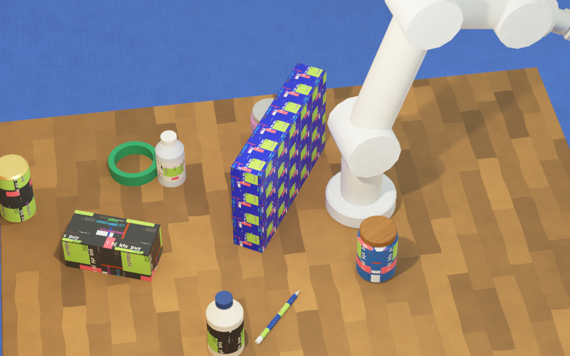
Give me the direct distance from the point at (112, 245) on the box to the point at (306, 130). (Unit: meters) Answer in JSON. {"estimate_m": 0.42}
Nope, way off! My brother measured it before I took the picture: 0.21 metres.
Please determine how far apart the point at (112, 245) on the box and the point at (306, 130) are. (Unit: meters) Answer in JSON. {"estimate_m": 0.21}
